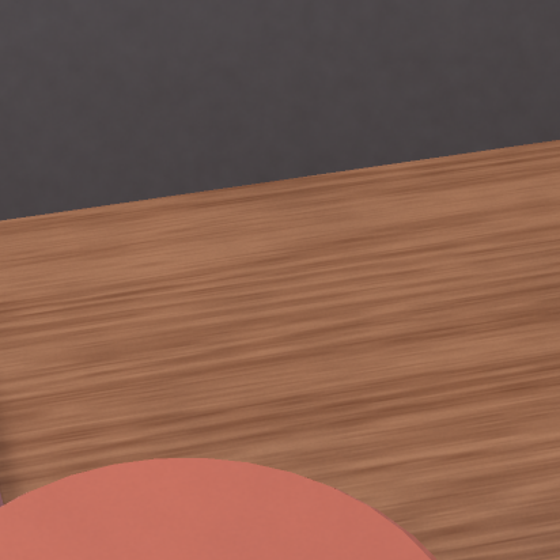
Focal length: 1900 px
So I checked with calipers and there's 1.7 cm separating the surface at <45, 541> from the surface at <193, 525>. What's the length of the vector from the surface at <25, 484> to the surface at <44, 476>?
around 0.5 cm
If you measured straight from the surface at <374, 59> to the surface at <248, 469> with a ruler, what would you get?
around 51.7 cm
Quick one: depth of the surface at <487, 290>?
around 46.4 cm
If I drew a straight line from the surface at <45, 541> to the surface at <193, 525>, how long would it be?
1.7 cm
